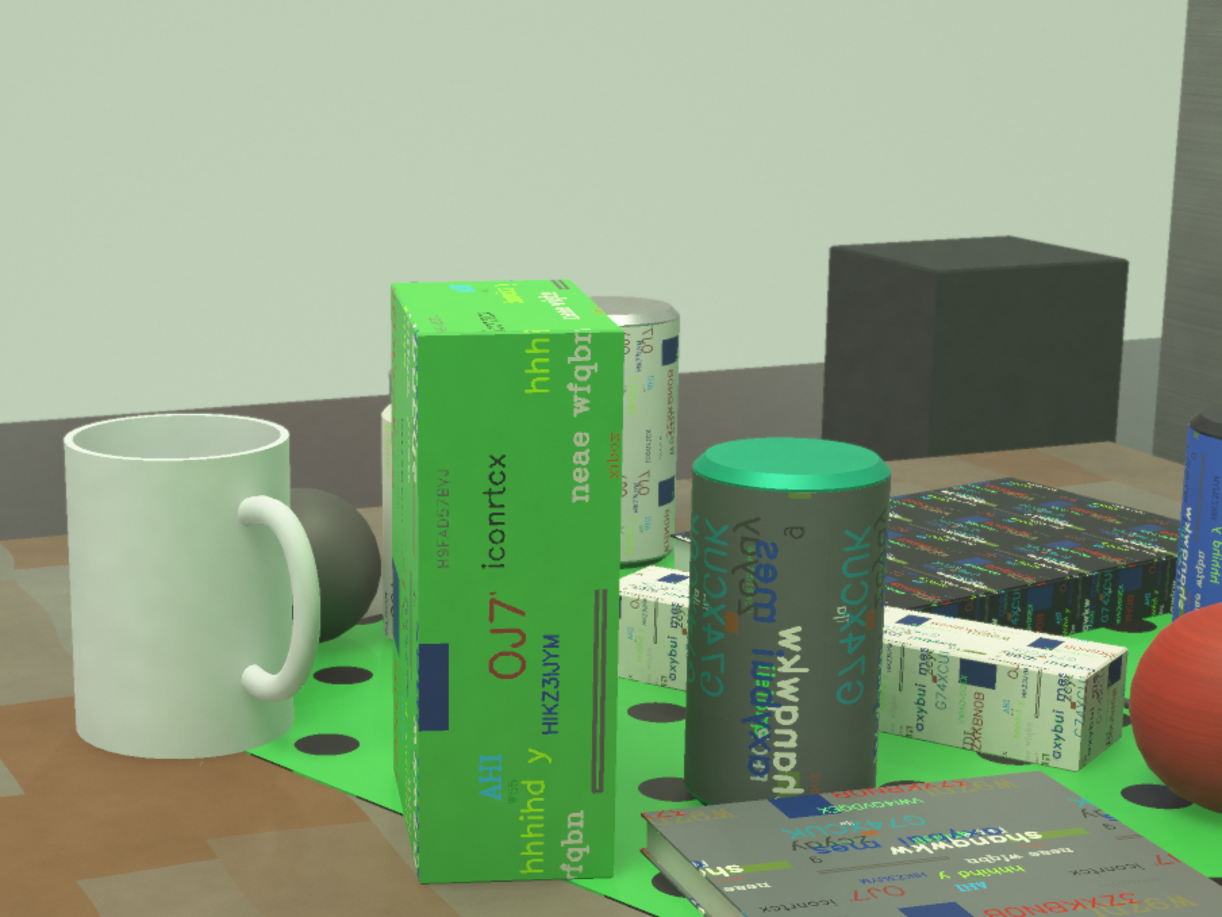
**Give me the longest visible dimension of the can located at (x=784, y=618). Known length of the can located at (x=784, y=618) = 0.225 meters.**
According to the information above, 0.225 meters.

